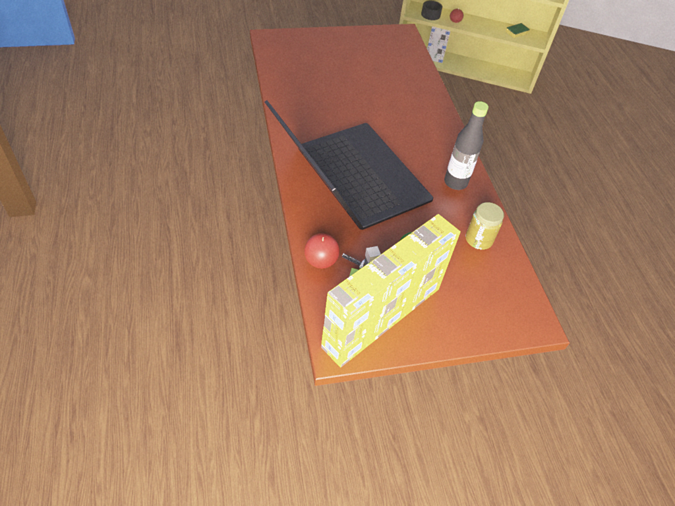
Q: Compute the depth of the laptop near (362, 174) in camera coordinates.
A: about 144.7 cm
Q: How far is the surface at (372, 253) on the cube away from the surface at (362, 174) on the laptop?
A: about 33.4 cm
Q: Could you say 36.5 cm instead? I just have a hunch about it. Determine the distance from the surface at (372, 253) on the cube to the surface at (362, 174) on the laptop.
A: about 33.4 cm
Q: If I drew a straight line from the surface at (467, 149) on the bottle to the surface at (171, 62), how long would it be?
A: about 200.3 cm
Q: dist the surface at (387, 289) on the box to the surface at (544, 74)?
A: about 246.6 cm
